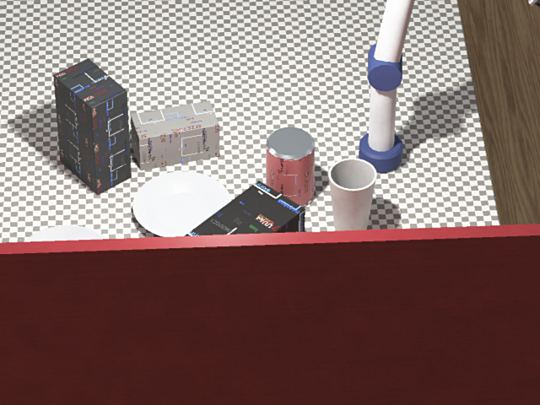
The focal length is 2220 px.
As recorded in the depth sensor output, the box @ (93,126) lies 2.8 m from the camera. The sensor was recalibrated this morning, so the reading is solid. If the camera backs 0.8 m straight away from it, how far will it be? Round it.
3.6 m
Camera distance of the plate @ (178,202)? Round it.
approximately 2.9 m
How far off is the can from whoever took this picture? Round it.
approximately 2.8 m
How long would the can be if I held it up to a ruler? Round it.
approximately 0.1 m
